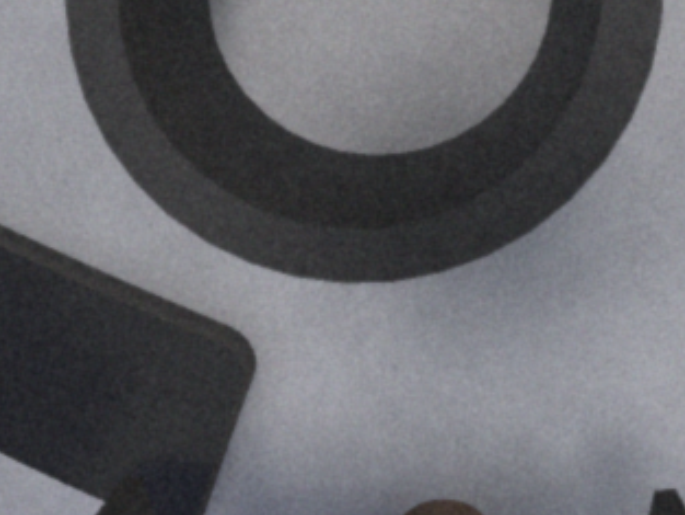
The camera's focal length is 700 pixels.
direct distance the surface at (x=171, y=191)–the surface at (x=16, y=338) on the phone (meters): 0.1
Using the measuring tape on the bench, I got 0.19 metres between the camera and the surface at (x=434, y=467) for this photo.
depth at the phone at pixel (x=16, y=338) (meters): 0.18
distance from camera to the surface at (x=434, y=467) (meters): 0.19
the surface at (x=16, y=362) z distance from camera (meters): 0.18
